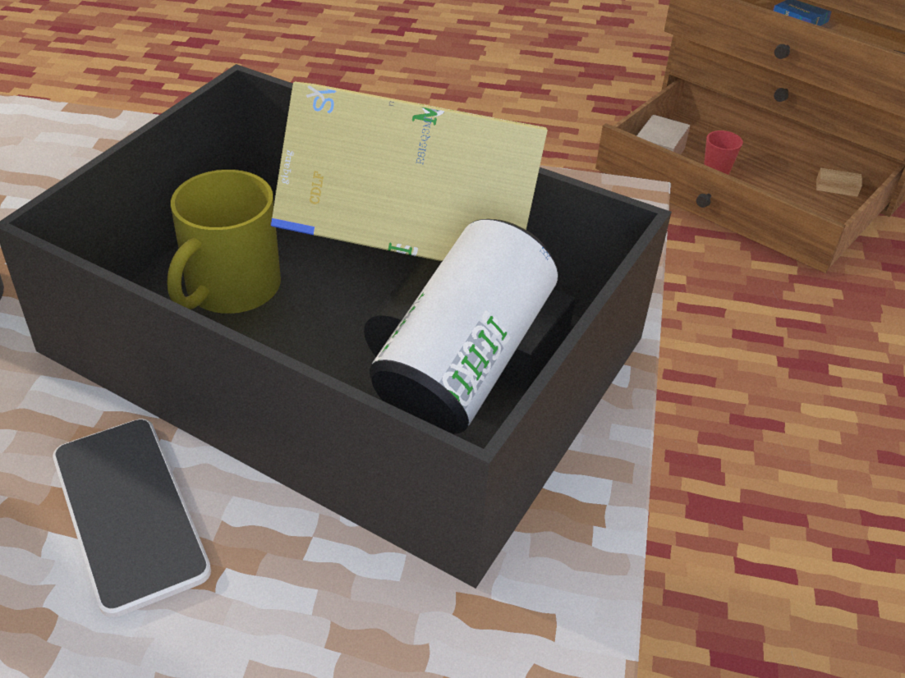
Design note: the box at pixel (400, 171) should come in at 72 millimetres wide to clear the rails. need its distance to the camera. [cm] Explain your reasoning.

True size ≈ 9.6 cm
Edges: (393, 251), (420, 105)
Size in pixels = sqrt((420 - 393)^2 + (251 - 105)^2) = 148 px
Focal length ≈ 1010 px
Distance = focal length * true size / size in pixels = 1010 * 9.6 / 148 = 65.5 cm
